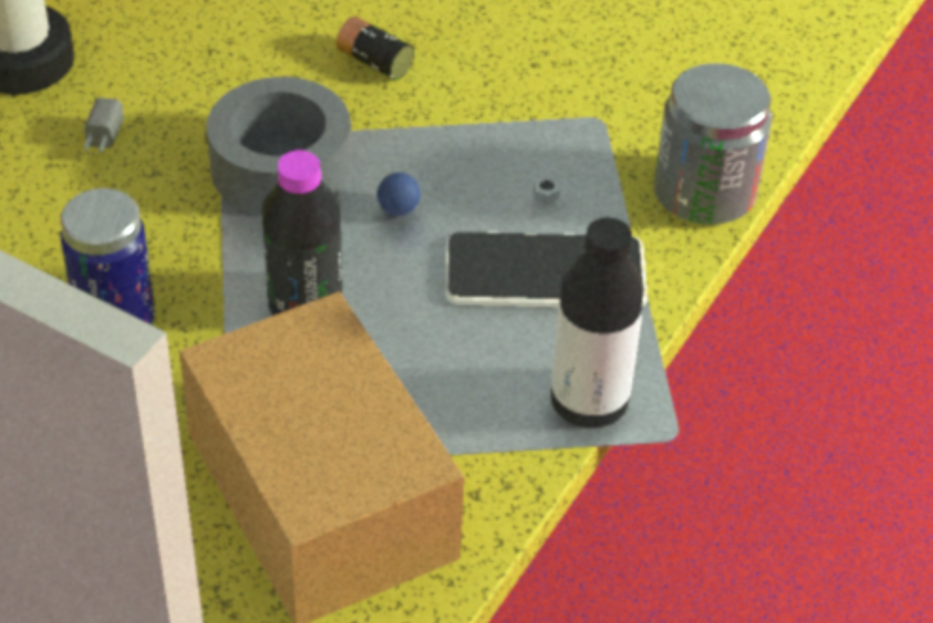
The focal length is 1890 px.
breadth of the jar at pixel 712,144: 0.08 m
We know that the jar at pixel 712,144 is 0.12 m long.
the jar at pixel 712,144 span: 0.12 m
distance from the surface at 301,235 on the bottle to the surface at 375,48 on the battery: 0.3 m
